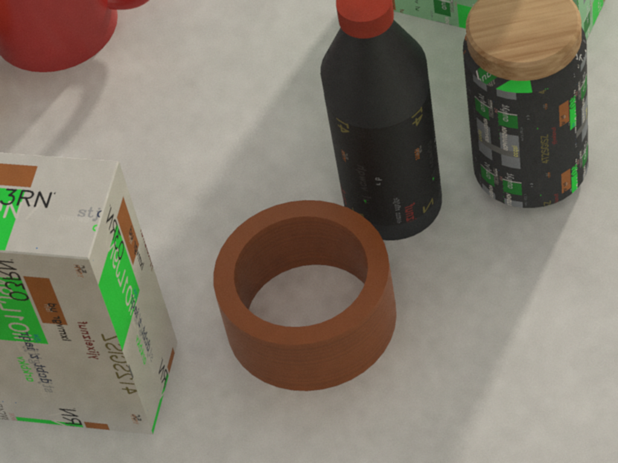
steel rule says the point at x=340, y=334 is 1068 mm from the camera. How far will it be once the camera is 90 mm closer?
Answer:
That comes to 978 mm.
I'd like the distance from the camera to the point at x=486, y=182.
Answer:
1156 mm.
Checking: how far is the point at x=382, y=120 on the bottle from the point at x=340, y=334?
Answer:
120 mm
